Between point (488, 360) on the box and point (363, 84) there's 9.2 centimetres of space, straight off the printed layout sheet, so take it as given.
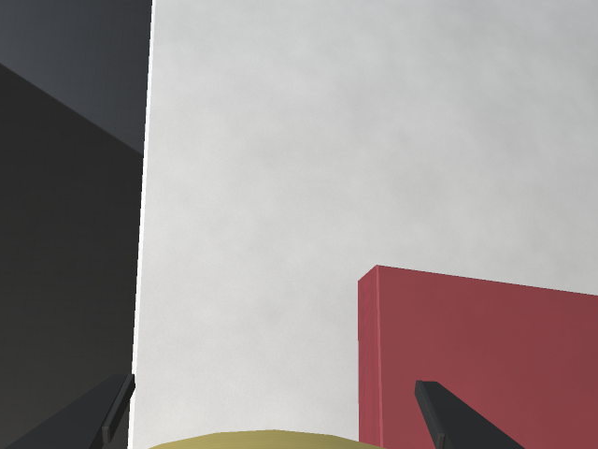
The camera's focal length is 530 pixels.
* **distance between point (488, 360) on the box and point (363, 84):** 9.2 centimetres.
